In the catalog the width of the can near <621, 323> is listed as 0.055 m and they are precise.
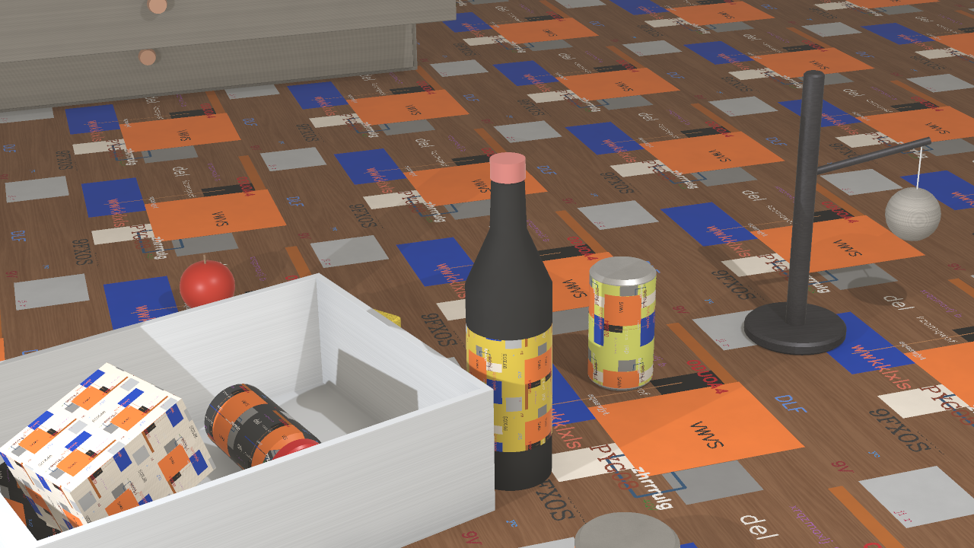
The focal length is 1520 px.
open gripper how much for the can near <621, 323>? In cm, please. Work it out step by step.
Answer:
True size ≈ 5.5 cm, as given
Answer: 5.5 cm
